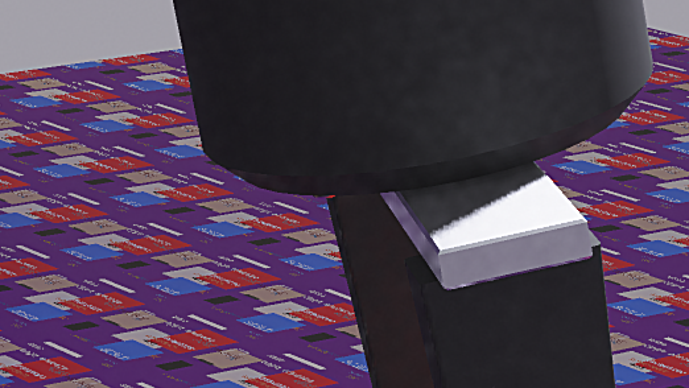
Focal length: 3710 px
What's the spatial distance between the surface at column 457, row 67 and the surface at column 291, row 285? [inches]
about 176 inches
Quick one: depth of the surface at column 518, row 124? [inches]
about 21.6 inches
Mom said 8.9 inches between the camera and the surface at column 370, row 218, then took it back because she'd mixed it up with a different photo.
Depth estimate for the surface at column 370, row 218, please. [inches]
about 24.9 inches
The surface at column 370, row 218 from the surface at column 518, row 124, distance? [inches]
about 3.4 inches
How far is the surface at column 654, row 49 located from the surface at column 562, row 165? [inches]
about 35.6 inches
